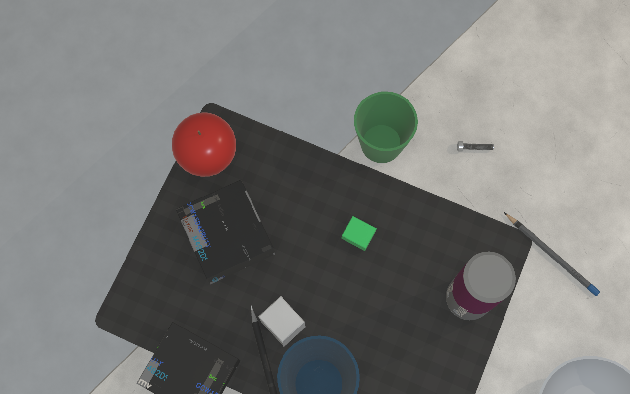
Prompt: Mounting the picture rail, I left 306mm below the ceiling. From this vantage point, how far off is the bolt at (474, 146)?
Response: 1019mm.

